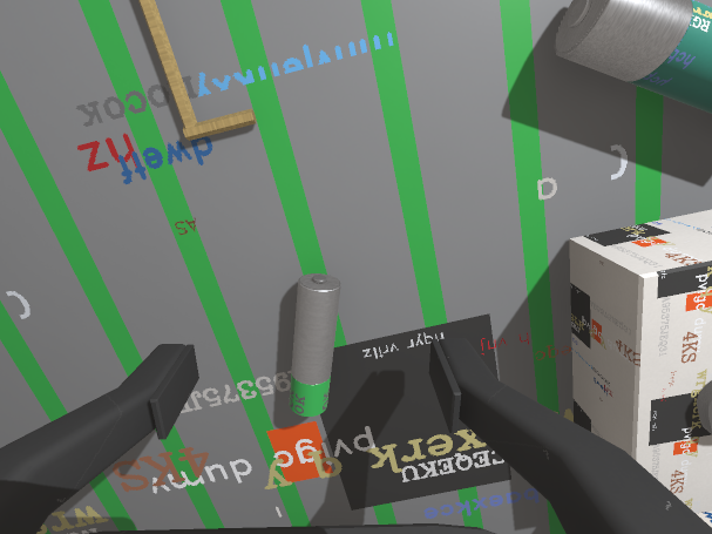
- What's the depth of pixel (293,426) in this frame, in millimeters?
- Roughly 158 millimeters
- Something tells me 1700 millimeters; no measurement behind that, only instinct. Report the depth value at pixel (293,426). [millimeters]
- Roughly 158 millimeters
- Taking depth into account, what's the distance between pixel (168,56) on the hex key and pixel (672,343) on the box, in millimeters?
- Roughly 162 millimeters
